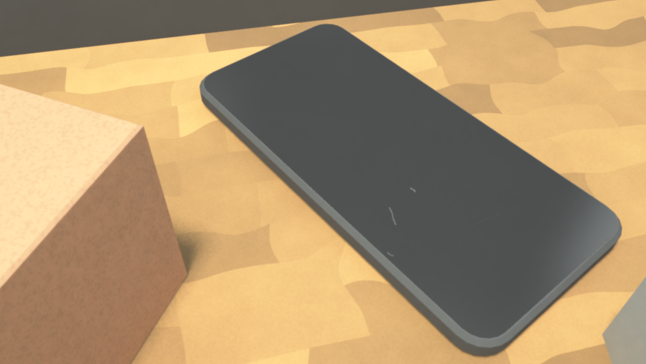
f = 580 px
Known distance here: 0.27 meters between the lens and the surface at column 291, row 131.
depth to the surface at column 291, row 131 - 0.27 meters
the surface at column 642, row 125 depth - 0.291 meters
